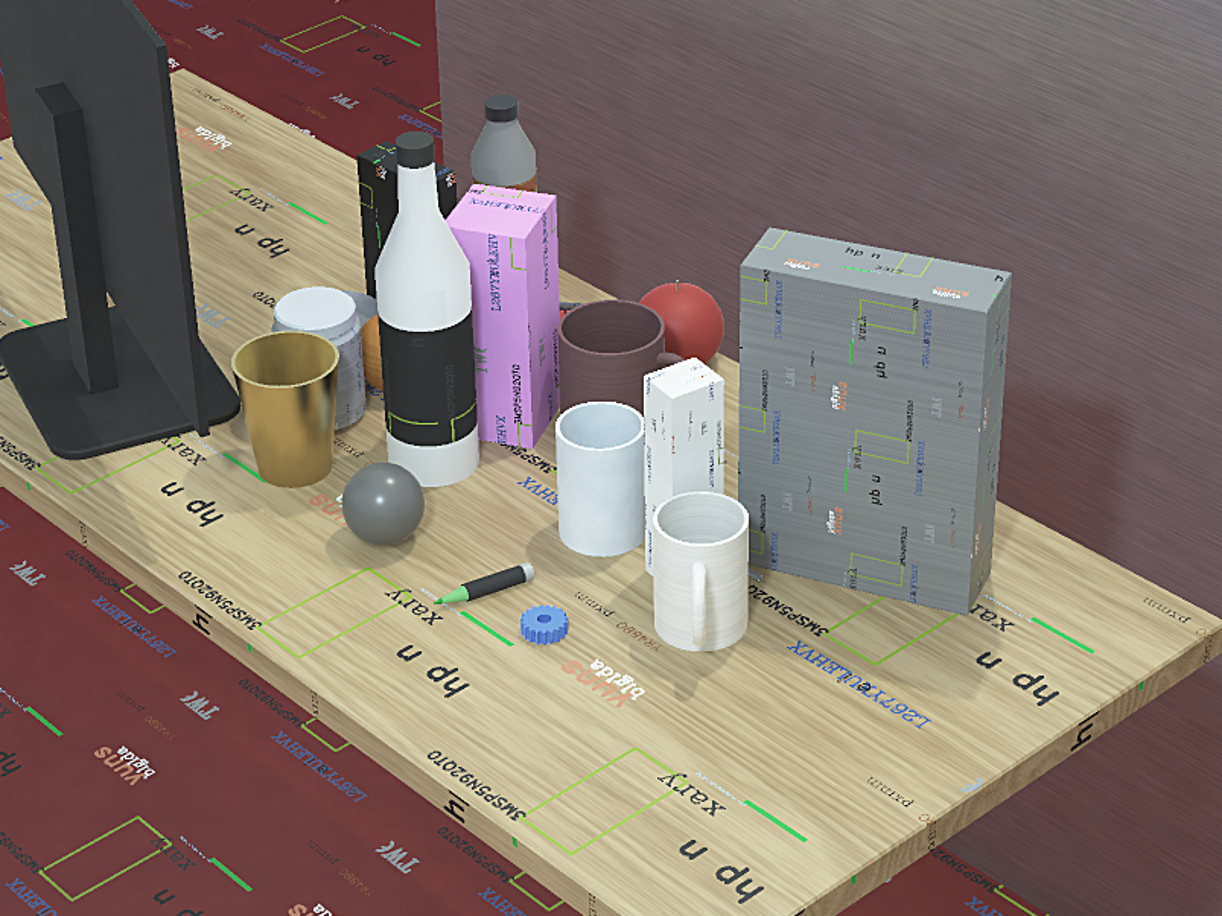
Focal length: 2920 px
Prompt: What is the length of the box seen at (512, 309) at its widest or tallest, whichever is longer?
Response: About 0.22m

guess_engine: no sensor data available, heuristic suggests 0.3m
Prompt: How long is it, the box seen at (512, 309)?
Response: About 0.22m

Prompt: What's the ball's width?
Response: About 0.06m

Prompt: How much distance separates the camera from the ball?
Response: About 2.3m

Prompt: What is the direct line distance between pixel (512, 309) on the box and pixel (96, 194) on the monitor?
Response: About 0.36m

